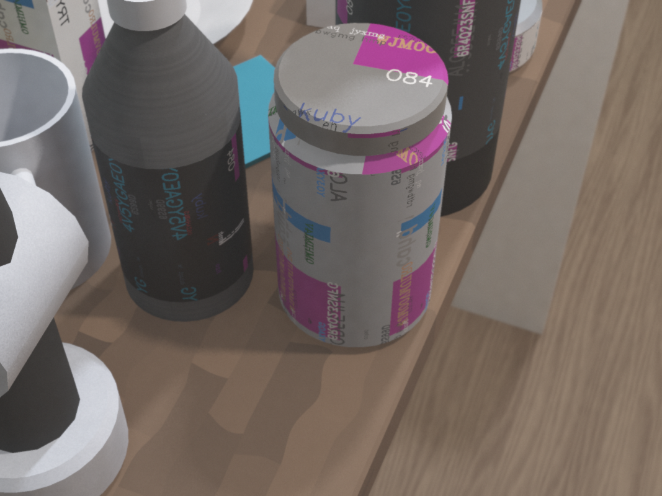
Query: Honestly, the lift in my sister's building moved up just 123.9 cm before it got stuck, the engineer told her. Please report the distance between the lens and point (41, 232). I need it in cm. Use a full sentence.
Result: The camera is separated from point (41, 232) by 35 centimeters.
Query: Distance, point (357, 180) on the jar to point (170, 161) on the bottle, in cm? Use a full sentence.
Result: As the crow flies, point (357, 180) on the jar to point (170, 161) on the bottle is 7.8 centimeters.
